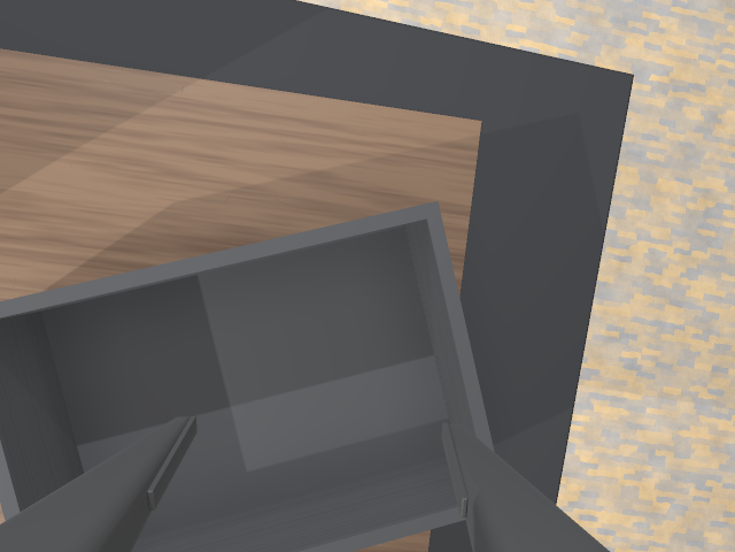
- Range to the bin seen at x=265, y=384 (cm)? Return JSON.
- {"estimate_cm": 32}
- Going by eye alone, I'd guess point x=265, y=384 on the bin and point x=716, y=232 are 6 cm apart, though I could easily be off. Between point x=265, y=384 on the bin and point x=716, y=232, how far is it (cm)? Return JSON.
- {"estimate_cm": 135}
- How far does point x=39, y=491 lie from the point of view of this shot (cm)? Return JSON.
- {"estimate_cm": 26}
